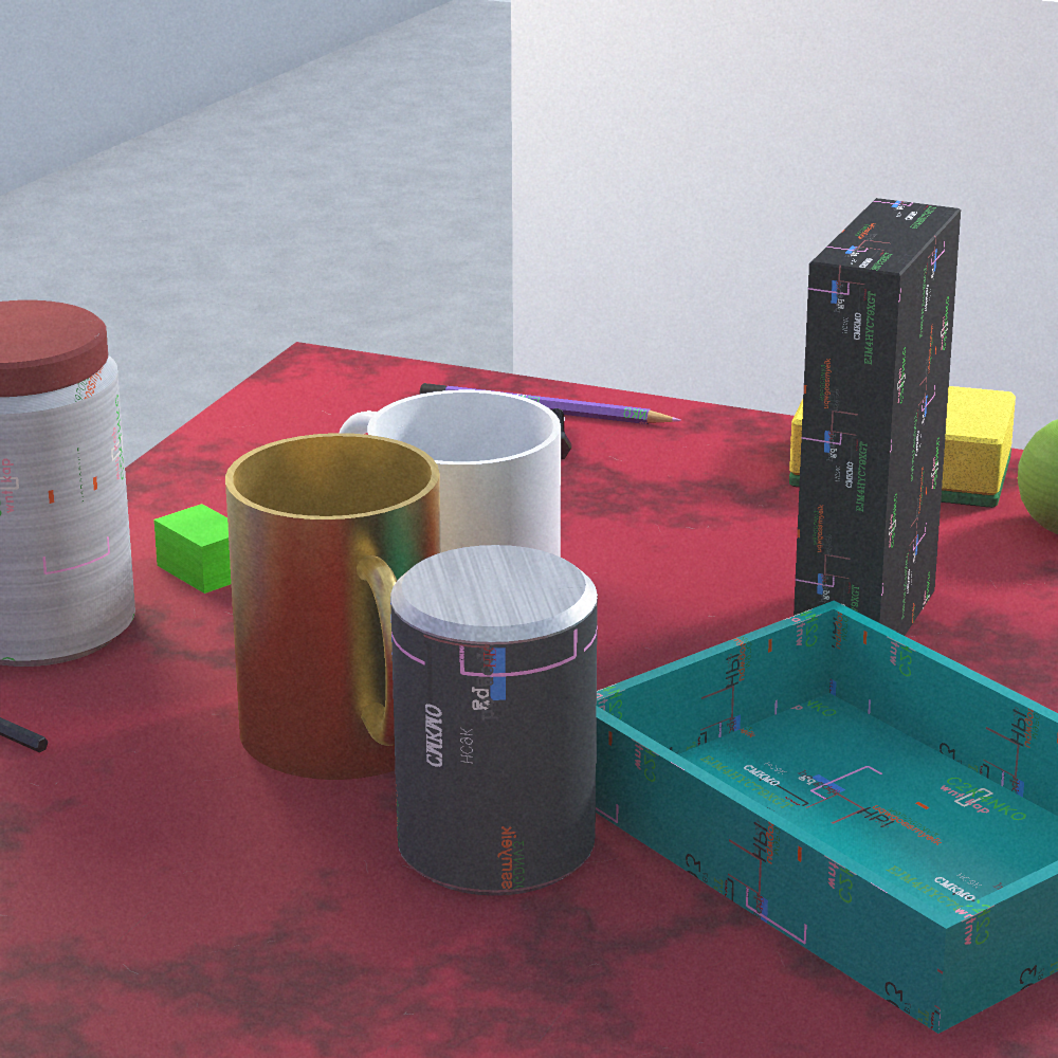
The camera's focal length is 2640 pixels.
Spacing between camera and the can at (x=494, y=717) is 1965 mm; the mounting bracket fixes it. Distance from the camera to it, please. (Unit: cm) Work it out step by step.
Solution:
Depth ≈ 196.5 cm, as given
So the depth is 196.5 cm.
